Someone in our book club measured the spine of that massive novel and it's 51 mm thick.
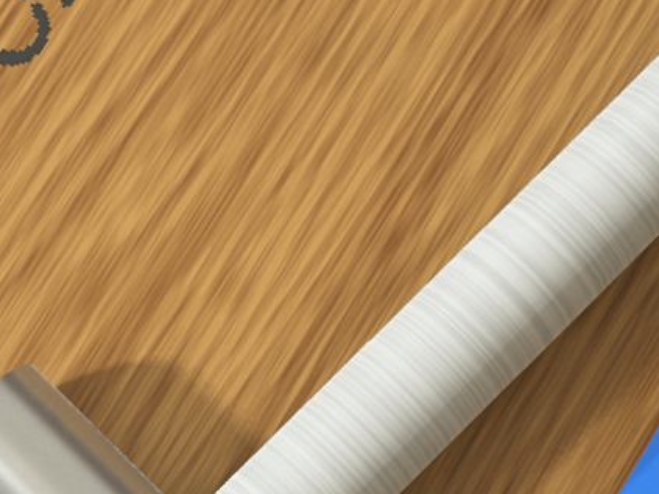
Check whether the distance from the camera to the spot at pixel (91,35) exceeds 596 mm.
yep
